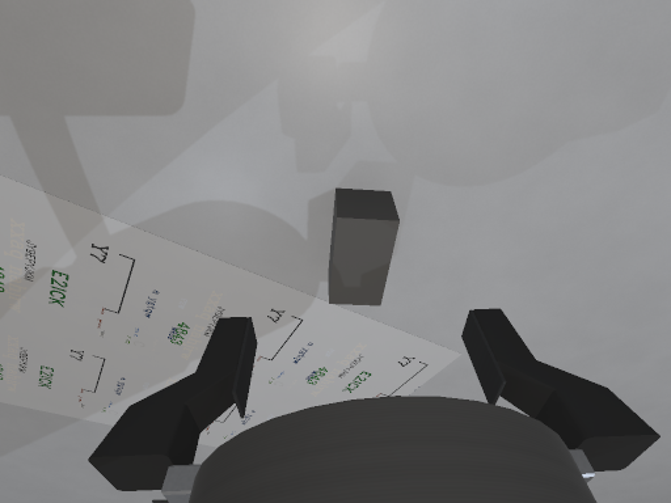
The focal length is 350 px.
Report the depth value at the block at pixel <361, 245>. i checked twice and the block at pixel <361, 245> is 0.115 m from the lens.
0.115 m, going by the figure you gave.

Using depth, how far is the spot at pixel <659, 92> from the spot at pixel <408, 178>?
It comes to 0.078 m.

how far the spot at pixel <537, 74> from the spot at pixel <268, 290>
It comes to 0.123 m.

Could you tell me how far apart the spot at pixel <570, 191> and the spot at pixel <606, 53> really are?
It comes to 0.045 m.

